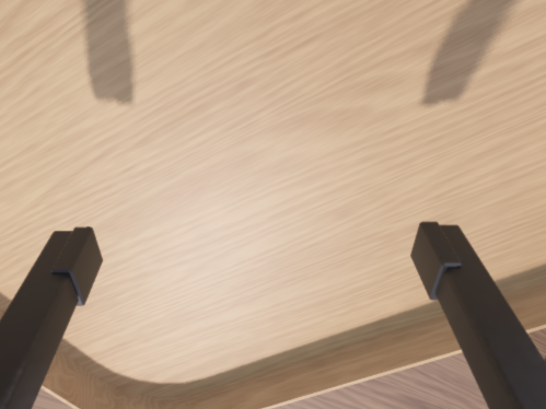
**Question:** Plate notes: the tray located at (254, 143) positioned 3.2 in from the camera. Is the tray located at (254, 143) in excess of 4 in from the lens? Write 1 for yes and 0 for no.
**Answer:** 0

